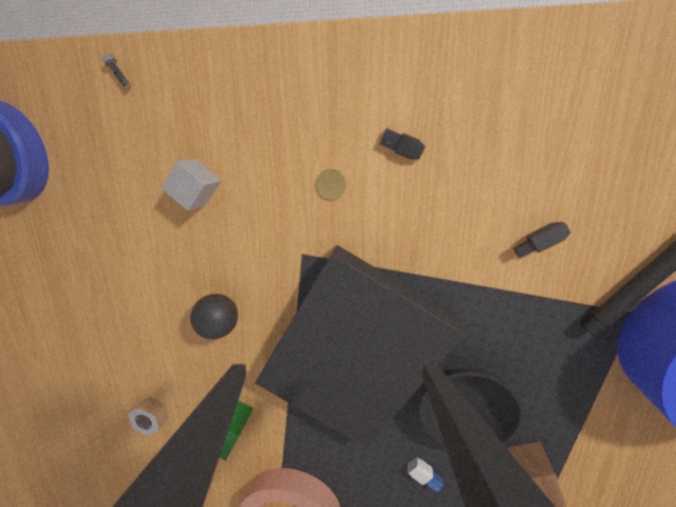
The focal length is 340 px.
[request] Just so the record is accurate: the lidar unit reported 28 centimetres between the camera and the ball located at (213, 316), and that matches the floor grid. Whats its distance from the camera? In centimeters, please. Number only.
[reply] 28
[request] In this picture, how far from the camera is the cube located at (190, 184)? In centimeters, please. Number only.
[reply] 26
